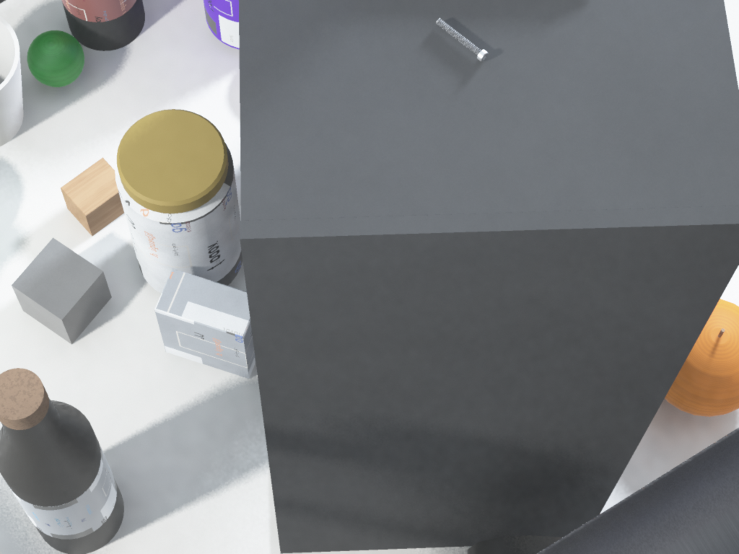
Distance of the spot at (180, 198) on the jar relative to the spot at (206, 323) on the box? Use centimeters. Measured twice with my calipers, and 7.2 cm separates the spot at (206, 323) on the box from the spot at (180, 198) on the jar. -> 7.2 cm
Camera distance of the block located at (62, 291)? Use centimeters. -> approx. 83.3 cm
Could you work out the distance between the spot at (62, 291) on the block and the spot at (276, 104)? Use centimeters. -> approx. 37.4 cm
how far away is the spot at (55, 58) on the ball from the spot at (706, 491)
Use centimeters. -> approx. 59.9 cm
